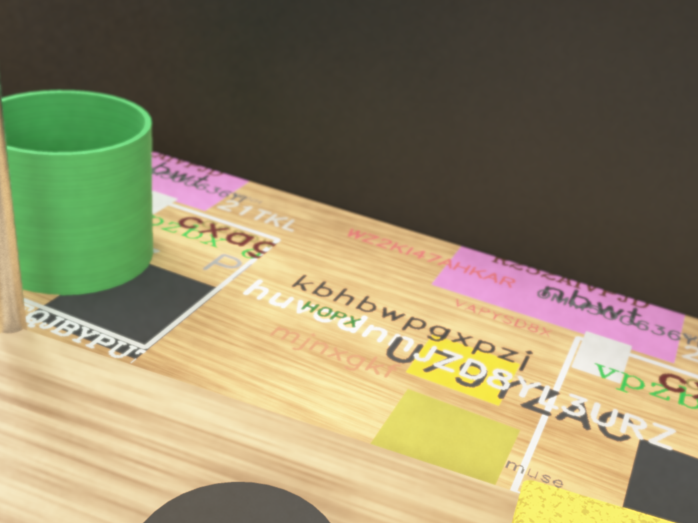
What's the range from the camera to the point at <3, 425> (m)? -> 0.349
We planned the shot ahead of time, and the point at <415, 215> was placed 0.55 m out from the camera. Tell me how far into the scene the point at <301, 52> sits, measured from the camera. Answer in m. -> 0.536
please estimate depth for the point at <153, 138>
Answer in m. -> 0.616
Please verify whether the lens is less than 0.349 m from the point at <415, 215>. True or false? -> false
